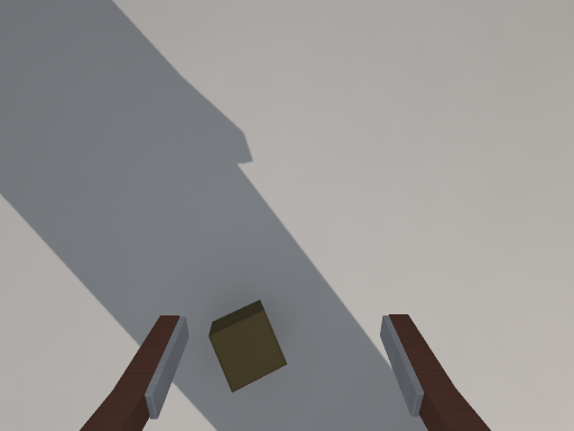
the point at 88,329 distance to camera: 0.15 m.
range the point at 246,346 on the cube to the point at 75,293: 0.09 m.
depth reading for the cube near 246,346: 0.13 m.
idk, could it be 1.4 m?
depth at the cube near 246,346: 0.13 m.
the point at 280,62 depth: 0.17 m.
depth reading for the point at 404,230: 0.18 m.
